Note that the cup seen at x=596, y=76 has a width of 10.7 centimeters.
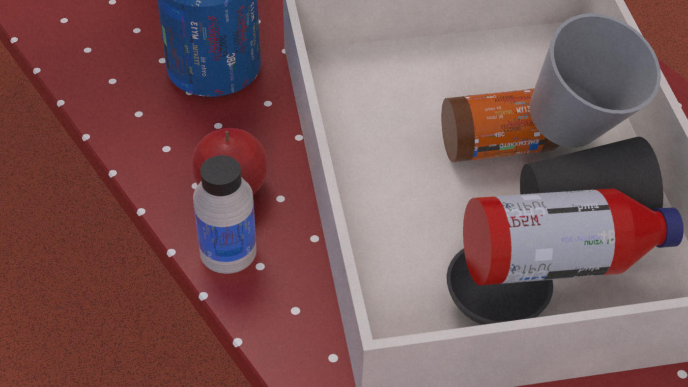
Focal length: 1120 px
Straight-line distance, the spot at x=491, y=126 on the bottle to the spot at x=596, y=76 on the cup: 9.8 centimeters.
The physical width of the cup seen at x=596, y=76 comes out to 10.7 centimeters.
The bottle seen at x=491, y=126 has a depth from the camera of 93.3 centimeters.
